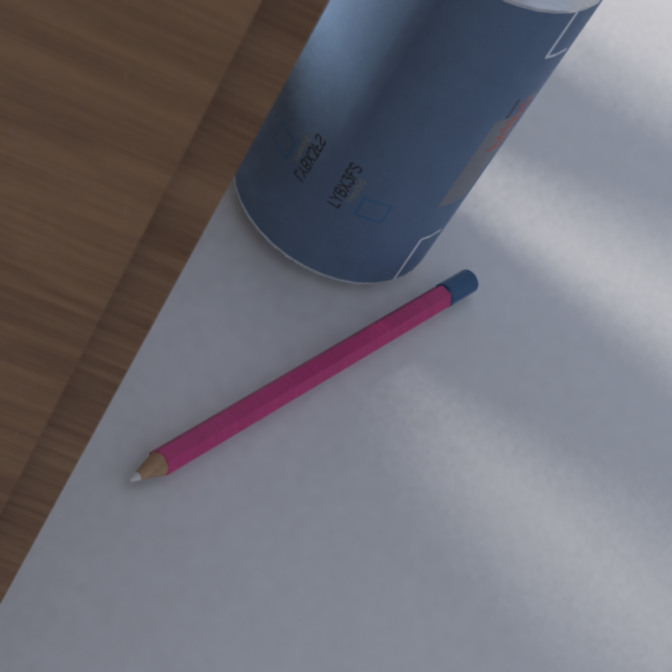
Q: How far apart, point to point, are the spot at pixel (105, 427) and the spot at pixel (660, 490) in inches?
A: 6.9 in
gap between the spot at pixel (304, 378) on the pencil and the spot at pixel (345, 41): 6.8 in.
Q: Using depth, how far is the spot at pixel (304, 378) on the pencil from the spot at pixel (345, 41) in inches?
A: 6.8 in
